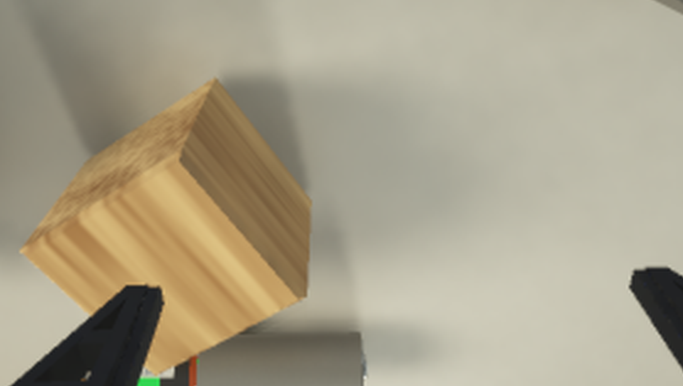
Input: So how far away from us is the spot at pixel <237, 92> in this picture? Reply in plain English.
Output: The camera is 161 millimetres from the spot at pixel <237, 92>.
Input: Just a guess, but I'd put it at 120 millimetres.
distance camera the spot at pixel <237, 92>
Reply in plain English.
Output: I'd say 161 millimetres.
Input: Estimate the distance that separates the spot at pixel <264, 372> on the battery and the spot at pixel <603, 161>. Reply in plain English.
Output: Estimated: 115 millimetres.
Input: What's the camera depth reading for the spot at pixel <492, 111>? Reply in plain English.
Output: Estimated at 165 millimetres.
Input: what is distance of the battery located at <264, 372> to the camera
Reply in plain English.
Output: Approximately 187 millimetres.
